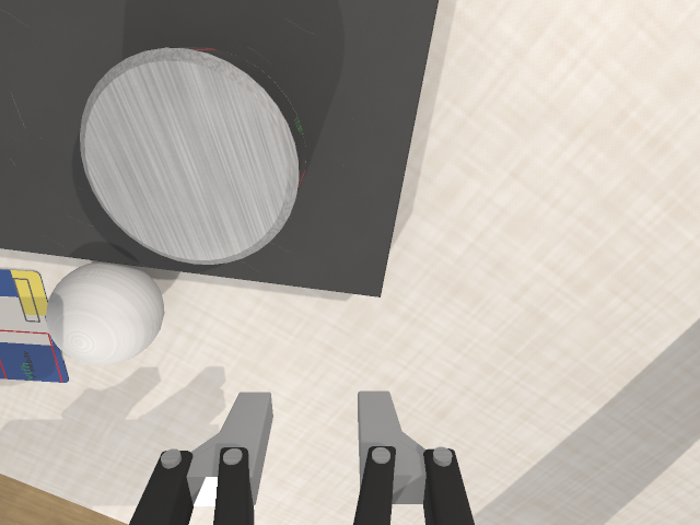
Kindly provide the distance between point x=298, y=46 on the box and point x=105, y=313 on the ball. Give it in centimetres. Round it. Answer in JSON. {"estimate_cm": 16}
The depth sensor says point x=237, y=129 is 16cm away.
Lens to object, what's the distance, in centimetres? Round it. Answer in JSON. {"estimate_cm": 16}
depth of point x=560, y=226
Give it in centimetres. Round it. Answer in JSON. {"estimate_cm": 24}
